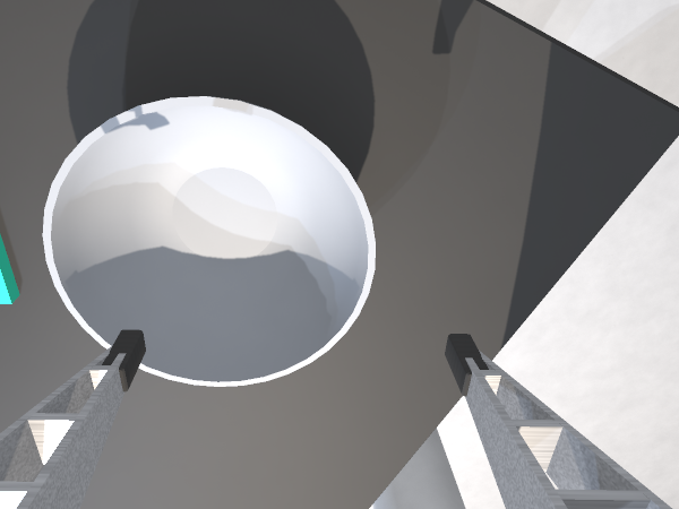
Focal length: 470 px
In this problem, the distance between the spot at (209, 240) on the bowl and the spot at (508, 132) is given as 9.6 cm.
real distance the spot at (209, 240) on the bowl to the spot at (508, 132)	9.6 cm
